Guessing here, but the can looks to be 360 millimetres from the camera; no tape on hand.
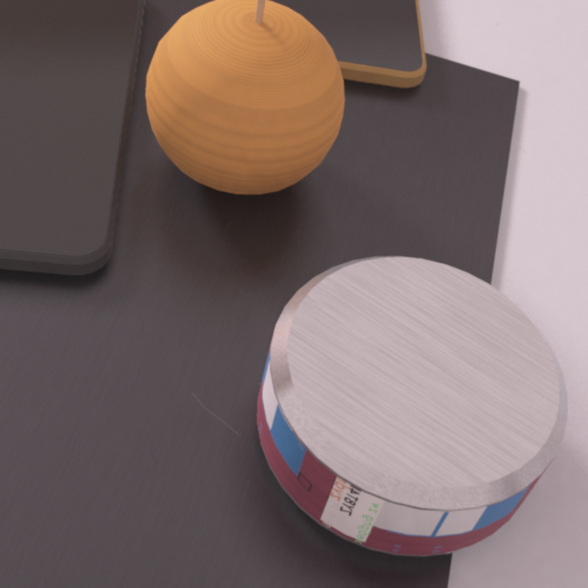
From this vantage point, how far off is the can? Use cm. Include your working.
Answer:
Real span ≈ 8.0 cm
Opposite edges: (272, 338), (542, 474)
Span in pixels = √((542 − 272)² + (474 − 338)²) = 302 px
Focal length ≈ 980 px
Depth = focal length × real span ÷ span in pixels = 980 × 8.0 ÷ 302 = 26.0 cm
